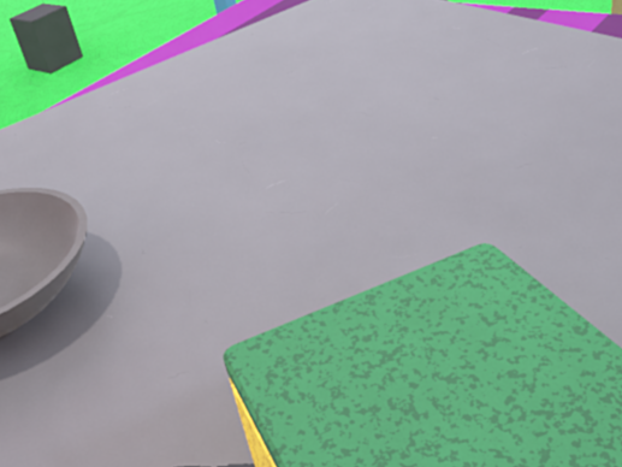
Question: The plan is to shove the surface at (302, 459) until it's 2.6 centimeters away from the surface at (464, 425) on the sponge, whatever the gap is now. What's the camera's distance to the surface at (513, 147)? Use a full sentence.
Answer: In camera coordinates, the surface at (513, 147) has a depth of 30.4 centimeters.

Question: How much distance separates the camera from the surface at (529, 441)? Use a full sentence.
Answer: Along the camera's viewing axis, the surface at (529, 441) is 14.1 centimeters out.

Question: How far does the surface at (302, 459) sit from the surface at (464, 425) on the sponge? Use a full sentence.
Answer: Taking depth into account, the surface at (464, 425) on the sponge and the surface at (302, 459) are 3.2 centimeters apart.

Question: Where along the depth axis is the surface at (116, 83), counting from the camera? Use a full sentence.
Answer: The camera sees the surface at (116, 83) at a depth of 42.5 centimeters.

